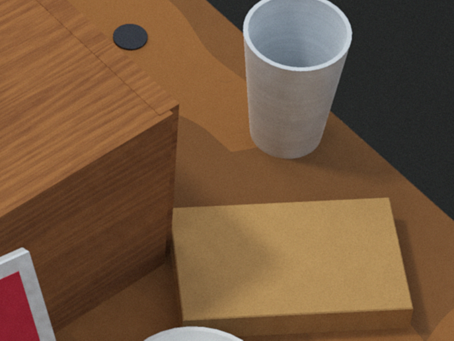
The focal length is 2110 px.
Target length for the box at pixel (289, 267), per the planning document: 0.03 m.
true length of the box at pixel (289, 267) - 0.15 m
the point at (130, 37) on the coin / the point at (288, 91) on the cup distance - 0.17 m
